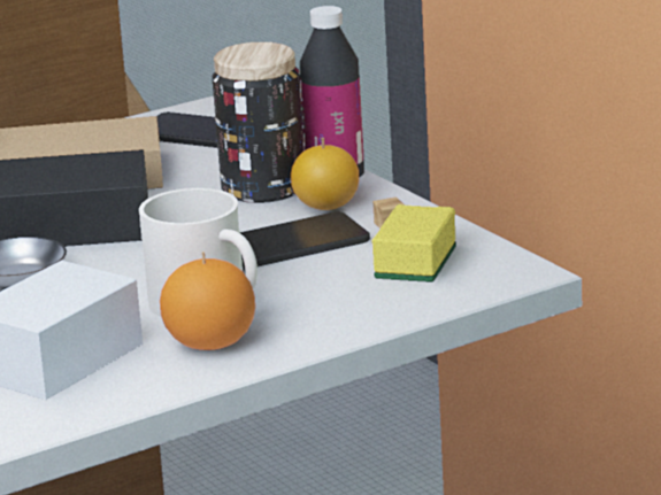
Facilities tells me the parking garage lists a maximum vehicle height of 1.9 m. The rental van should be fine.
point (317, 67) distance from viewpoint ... 2.31 m
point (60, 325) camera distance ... 1.94 m
